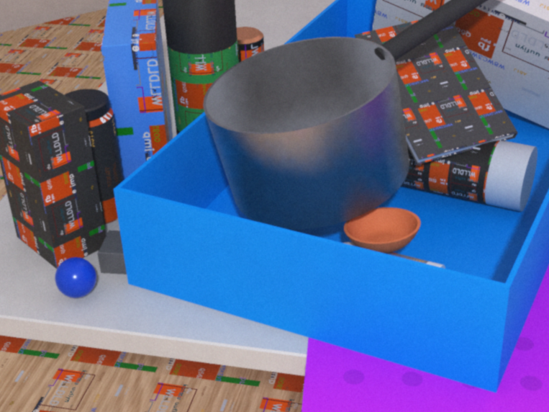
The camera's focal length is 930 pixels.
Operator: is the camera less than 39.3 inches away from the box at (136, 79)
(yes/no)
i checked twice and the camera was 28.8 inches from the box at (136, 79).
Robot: Yes
